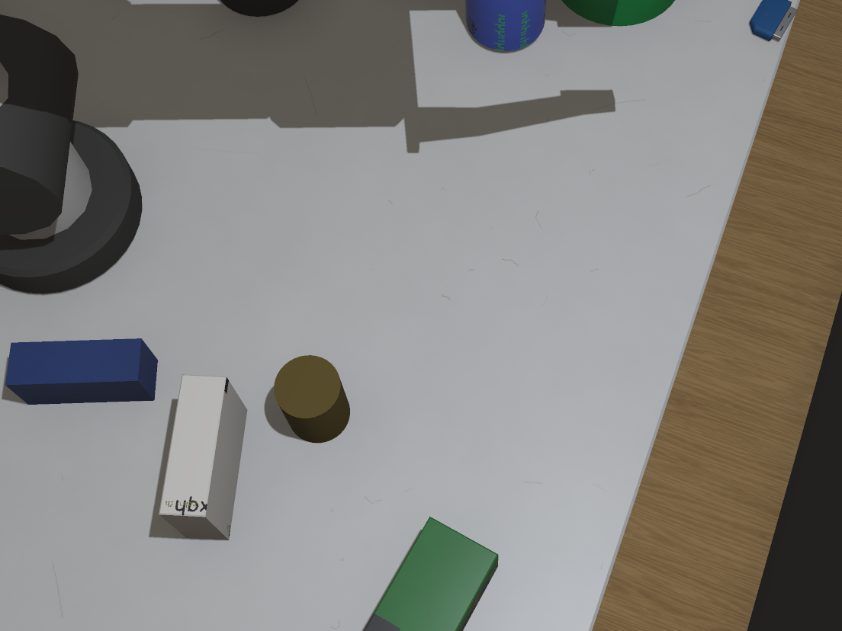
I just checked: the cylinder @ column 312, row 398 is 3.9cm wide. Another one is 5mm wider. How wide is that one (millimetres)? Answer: 44mm.
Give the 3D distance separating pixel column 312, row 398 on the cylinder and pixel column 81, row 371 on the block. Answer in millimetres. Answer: Around 151mm.
